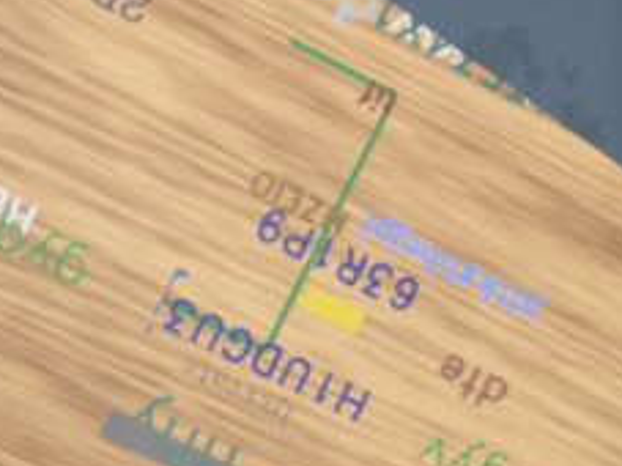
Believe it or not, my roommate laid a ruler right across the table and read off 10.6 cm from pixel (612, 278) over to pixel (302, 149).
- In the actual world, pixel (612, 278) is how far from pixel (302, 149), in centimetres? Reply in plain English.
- 10.6 cm, going by the figure you gave.
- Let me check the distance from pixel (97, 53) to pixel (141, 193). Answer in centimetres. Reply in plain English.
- I get 4.4 cm.
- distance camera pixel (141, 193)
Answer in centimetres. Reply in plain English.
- 27.7 cm.
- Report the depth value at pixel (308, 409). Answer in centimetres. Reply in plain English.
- 27.5 cm.
